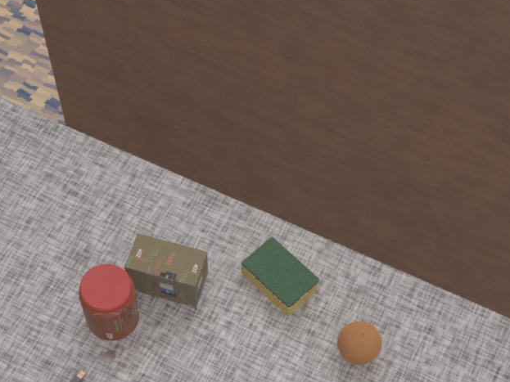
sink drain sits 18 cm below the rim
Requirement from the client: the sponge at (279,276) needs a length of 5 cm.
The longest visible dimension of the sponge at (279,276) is 12 cm.
